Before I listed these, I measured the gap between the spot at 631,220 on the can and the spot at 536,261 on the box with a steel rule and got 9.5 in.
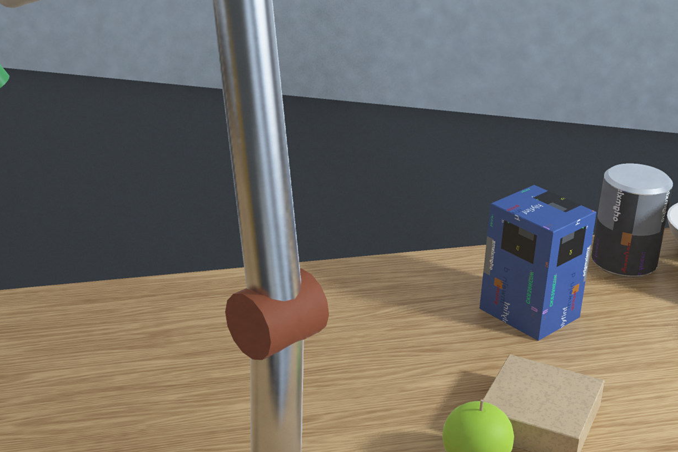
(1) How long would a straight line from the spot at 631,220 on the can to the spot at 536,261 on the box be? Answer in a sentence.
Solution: The segment joining the spot at 631,220 on the can and the spot at 536,261 on the box has a length of 9.5 in.
